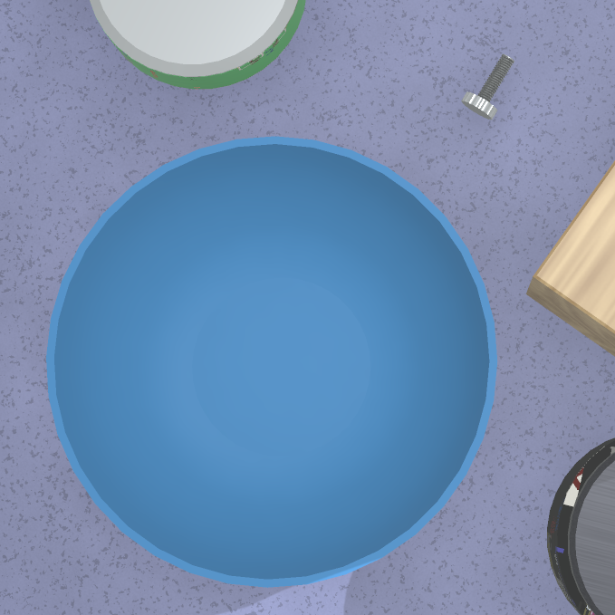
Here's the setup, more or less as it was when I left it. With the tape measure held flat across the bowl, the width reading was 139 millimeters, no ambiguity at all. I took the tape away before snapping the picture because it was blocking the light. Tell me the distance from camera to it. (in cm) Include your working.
Real size ~ 13.9 cm (from the question)
Endpoints: (112, 521), (431, 202)
Size in the image = sqrt((431 - 112)**2 + (521 - 202)**2) = 451 px
Focal length ~ 2160 px
Distance = focal length * real size / size in the image = 2160 * 13.9 / 451 = 66.6 cm
